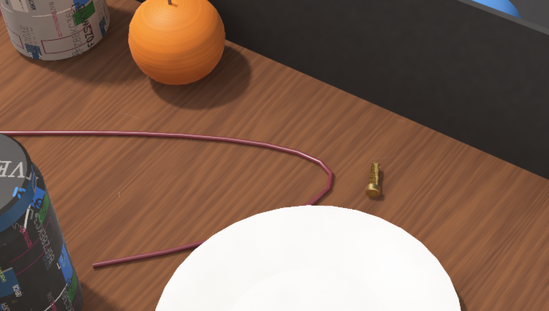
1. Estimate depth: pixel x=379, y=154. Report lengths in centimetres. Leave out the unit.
81.6
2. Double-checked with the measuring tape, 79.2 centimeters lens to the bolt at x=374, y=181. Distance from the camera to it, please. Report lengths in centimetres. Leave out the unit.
79.2
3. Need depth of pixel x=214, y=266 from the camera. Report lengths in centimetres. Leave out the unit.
75.1
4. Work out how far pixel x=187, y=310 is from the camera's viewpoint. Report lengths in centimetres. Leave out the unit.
73.2
